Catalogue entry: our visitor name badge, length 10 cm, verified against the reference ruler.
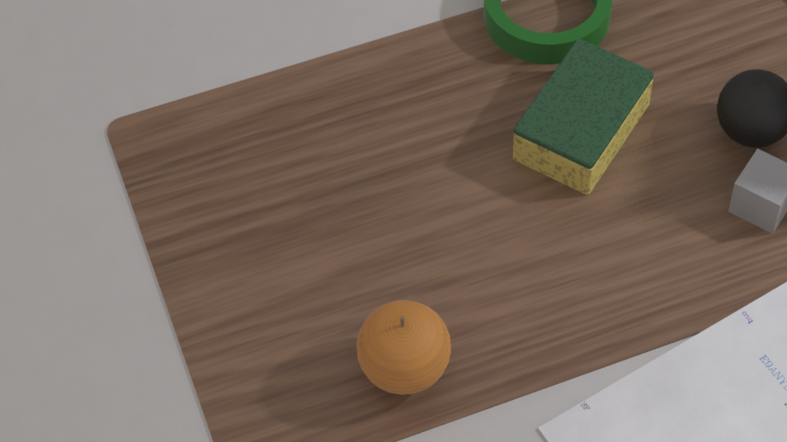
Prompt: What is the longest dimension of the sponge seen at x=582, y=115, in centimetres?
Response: Around 10 cm.

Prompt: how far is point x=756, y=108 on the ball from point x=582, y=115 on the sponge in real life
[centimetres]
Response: Around 12 cm.

